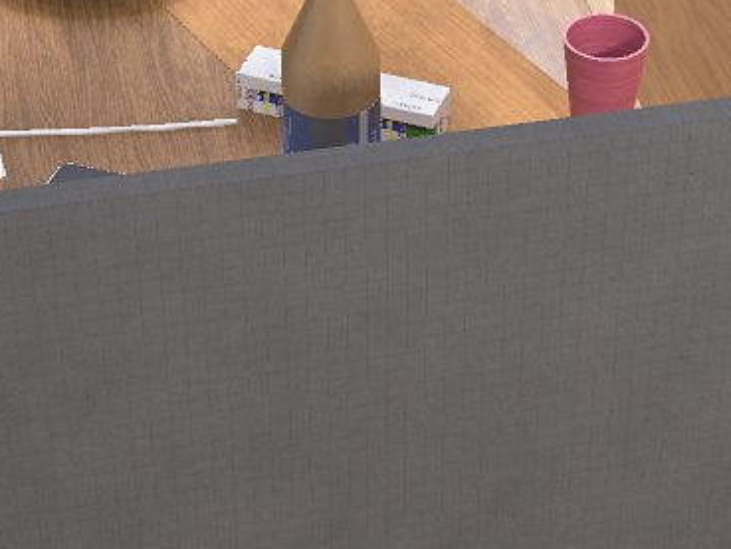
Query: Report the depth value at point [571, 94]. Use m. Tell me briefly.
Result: Point [571, 94] has a depth from the camera of 2.06 m.
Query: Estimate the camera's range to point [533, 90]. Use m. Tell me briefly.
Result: The range from the camera to point [533, 90] is 2.14 m.
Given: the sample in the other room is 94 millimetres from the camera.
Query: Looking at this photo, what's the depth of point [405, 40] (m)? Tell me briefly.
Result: In camera coordinates, point [405, 40] has a depth of 2.2 m.
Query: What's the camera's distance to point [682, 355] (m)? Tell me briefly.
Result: The camera sees point [682, 355] at a depth of 1.46 m.
